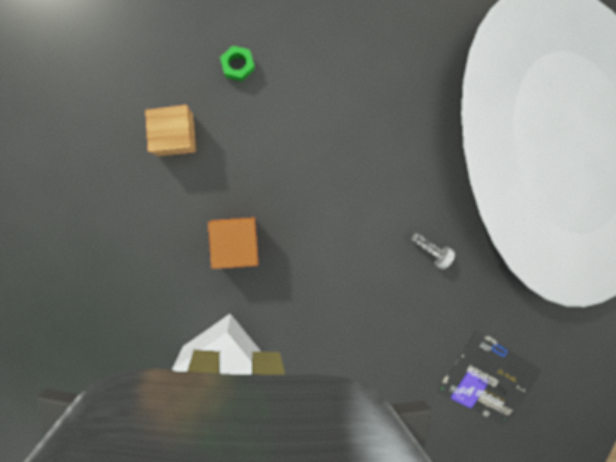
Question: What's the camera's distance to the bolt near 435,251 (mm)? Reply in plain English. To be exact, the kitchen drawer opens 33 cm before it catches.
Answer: That's 270 mm.

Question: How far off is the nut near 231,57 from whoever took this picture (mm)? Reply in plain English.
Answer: The camera is 247 mm from the nut near 231,57.

